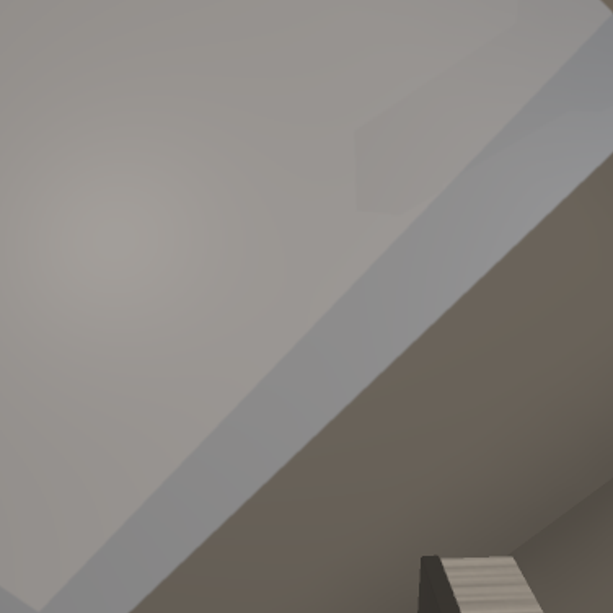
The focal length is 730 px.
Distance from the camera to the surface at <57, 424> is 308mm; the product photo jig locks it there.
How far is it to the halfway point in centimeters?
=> 15.4 cm.
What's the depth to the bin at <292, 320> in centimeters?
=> 27.9 cm.
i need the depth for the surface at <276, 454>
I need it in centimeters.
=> 30.1 cm.
